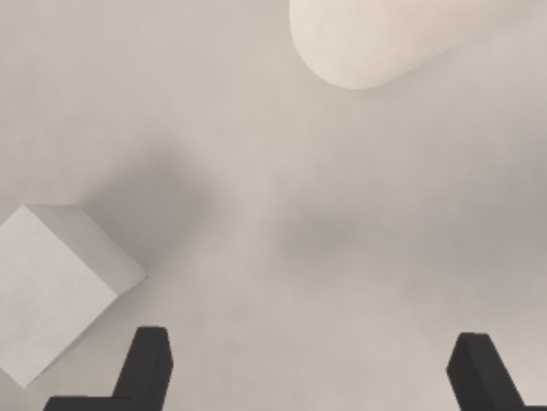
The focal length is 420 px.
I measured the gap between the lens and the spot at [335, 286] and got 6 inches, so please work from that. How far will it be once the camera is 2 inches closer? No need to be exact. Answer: 4 inches.
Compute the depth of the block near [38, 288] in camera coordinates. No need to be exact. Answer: 4 inches.
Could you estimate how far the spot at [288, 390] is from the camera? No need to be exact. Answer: 6 inches.
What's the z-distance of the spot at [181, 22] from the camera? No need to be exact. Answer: 6 inches.
